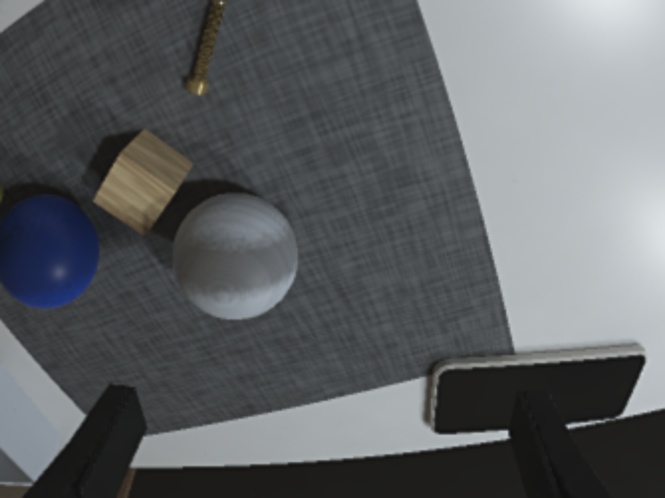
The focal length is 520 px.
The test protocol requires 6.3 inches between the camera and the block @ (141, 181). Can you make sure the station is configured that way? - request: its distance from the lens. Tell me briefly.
The depth is 8.4 inches.
